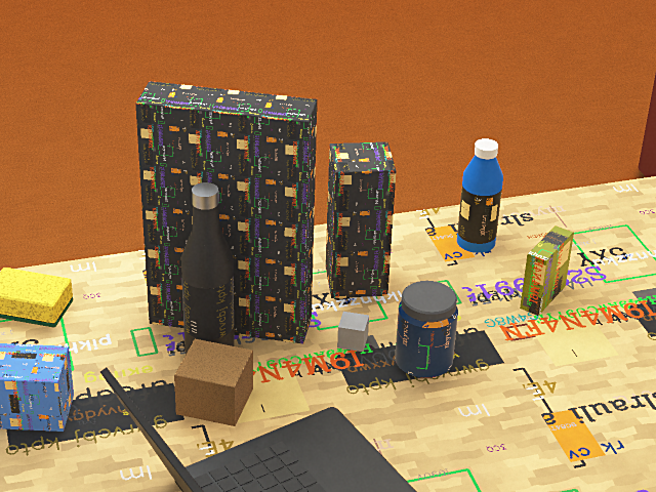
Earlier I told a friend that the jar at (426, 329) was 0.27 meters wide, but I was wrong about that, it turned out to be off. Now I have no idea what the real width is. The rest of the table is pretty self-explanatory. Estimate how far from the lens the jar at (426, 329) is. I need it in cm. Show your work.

Actual size ≈ 6.8 cm
Endpoints: (397, 327), (455, 331)
Size in the image = √((455 − 397)² + (331 − 327)²) = 58 px
Focal length ≈ 1350 px
Depth = focal length × actual size / size in the image = 1350 × 6.8 / 58 = 158.3 cm
